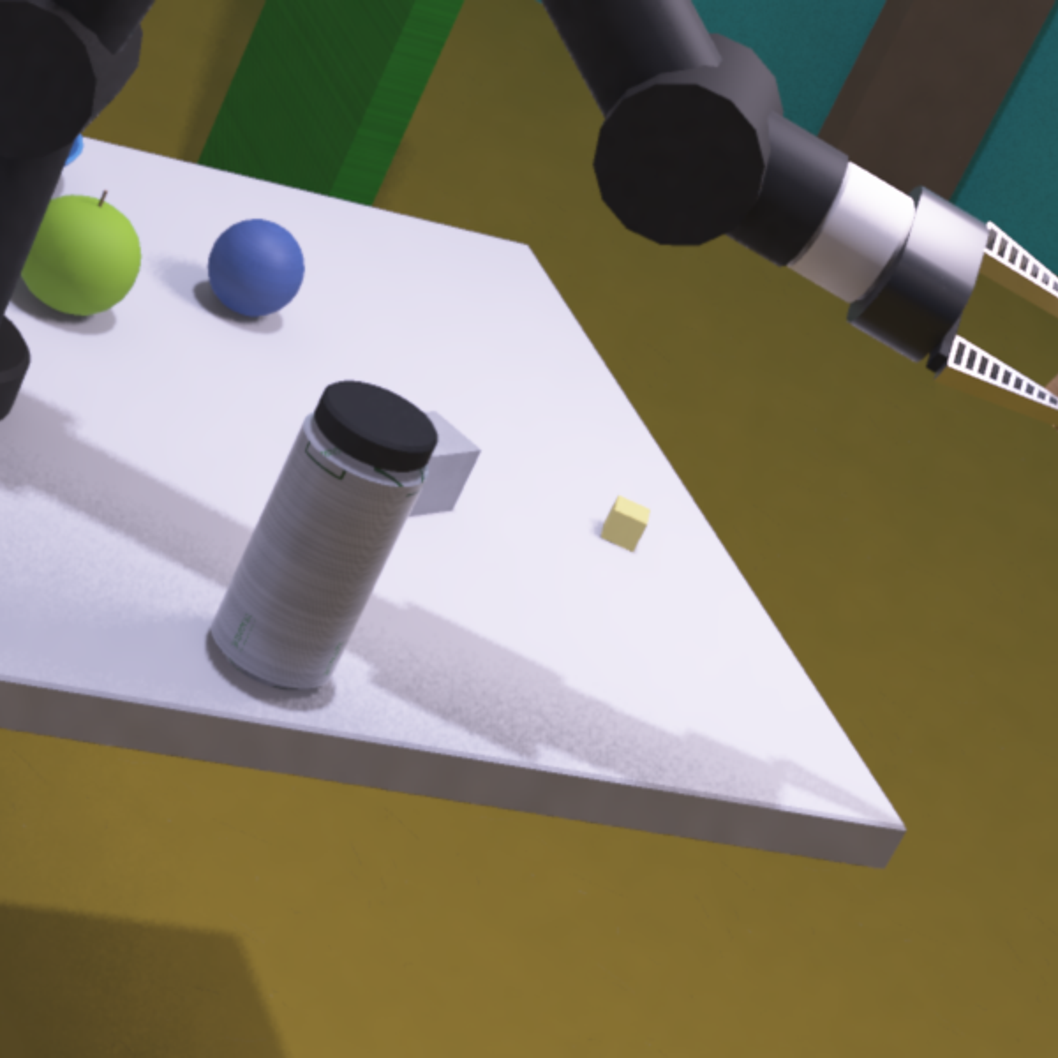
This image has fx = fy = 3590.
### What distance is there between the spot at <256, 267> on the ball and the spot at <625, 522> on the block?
0.26 m

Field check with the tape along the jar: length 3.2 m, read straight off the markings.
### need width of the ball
0.06 m

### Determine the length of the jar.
That 3.2 m doesn't fit this picture. I'd estimate 0.15 m.

